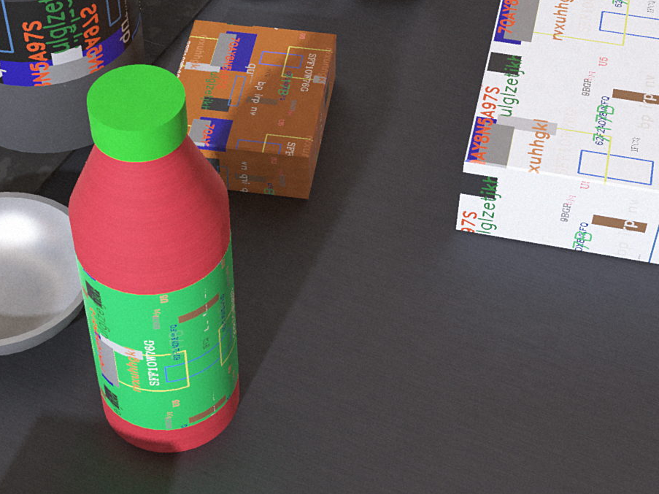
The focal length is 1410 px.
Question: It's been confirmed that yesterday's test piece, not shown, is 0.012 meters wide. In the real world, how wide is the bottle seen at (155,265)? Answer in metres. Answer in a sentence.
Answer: The physical width of the bottle seen at (155,265) comes out to 0.051 meters.

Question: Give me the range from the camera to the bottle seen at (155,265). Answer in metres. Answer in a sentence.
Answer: The bottle seen at (155,265) has a depth from the camera of 0.449 meters.

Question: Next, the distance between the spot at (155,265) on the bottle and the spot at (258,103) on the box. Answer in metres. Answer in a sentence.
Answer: From the spot at (155,265) on the bottle to the spot at (258,103) on the box it is 0.183 meters.

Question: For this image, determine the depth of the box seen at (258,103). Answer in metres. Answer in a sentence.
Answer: Relative to the camera, the box seen at (258,103) sits at a depth of 0.615 meters.

